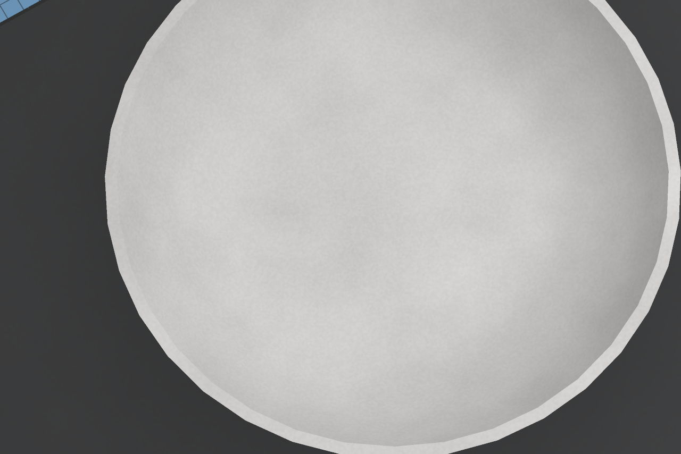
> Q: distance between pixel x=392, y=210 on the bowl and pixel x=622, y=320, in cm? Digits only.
6.9
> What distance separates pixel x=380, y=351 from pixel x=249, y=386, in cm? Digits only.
3.8
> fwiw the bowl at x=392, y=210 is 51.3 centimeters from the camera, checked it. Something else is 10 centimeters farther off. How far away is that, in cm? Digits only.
61.3
